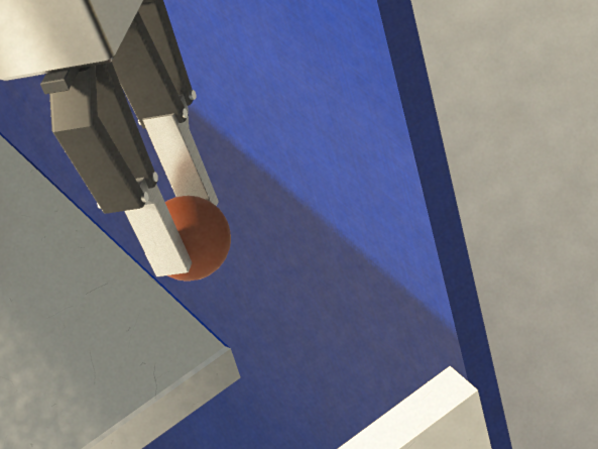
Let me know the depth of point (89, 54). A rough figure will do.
approx. 109 centimetres
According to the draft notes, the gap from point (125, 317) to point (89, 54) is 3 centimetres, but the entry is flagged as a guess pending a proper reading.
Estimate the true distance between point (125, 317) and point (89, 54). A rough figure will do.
approx. 40 centimetres
